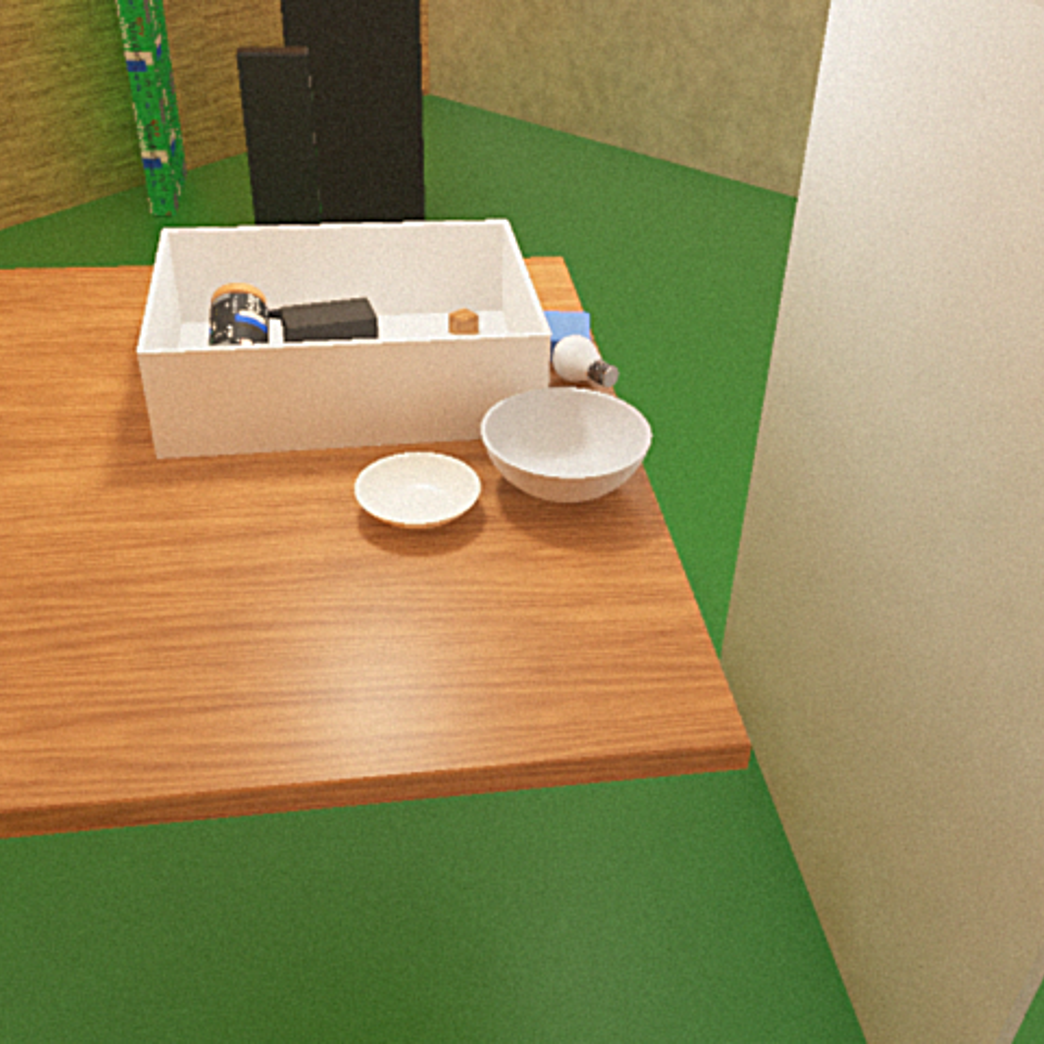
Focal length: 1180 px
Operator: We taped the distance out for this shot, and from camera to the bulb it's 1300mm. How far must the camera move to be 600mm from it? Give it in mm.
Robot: 700mm.
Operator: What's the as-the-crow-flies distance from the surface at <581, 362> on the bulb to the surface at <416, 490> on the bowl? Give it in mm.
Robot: About 271mm.
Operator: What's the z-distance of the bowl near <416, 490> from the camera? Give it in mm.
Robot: About 1140mm.
